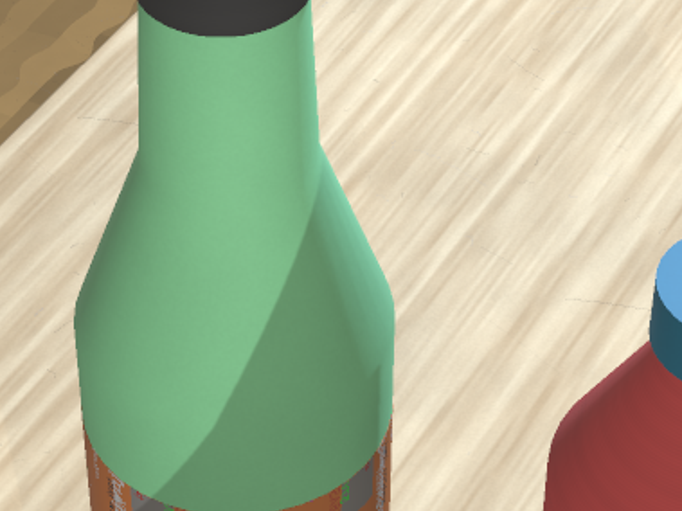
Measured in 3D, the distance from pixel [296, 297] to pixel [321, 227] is 0.5 in.
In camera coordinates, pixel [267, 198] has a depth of 16.7 in.
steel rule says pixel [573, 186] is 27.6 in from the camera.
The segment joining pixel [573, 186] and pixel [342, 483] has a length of 10 in.
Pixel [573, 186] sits 27.6 in from the camera.
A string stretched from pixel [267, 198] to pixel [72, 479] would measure 8.3 in.
